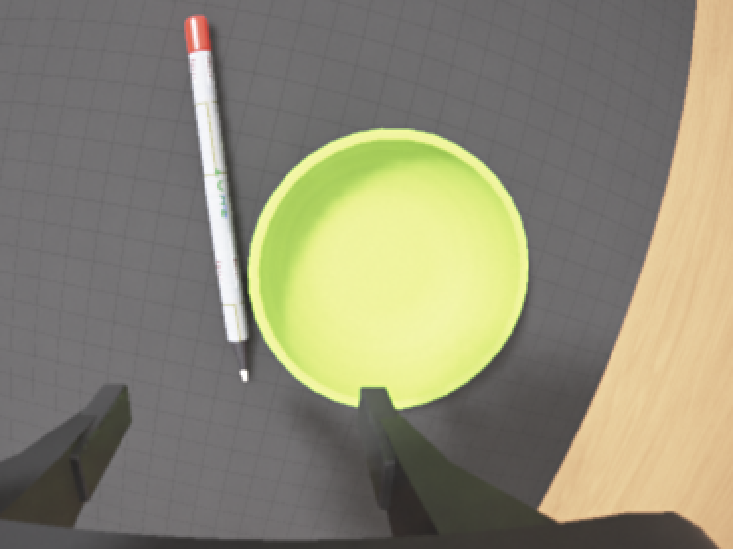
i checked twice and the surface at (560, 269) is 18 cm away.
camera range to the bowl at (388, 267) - 16.6 cm.
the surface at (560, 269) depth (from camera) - 18 cm.
